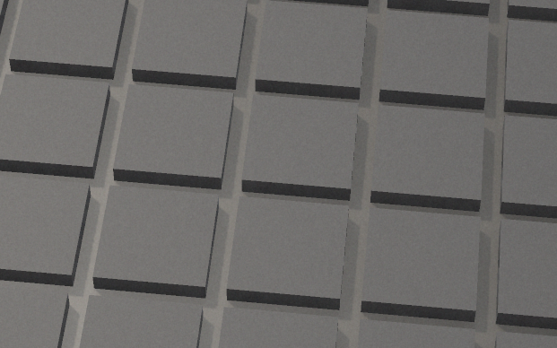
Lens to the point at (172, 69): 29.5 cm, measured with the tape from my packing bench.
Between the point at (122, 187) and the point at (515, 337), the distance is 6.1 cm.
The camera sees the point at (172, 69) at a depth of 29.5 cm.
